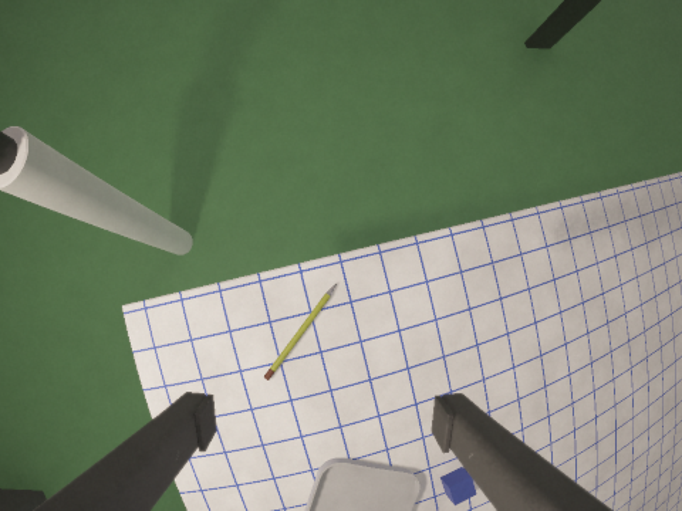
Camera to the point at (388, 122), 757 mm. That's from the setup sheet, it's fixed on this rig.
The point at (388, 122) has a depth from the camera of 757 mm.
